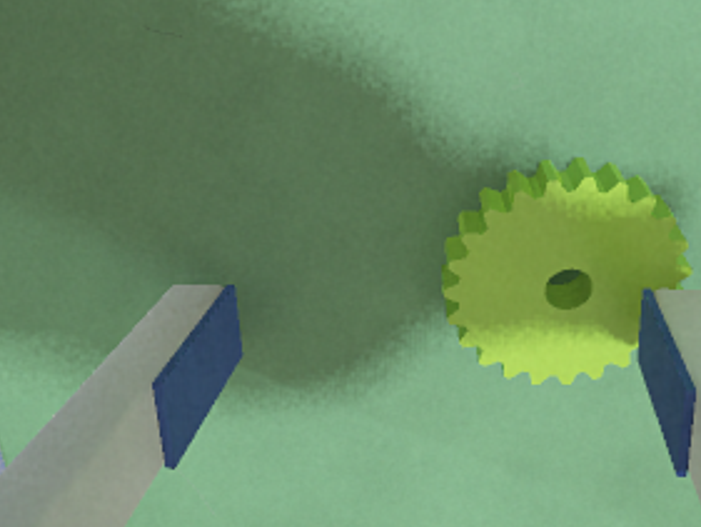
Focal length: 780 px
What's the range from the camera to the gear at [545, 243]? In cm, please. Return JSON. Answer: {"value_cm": 13.9}
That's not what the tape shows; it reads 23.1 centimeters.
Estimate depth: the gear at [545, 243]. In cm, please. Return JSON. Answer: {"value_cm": 23.1}
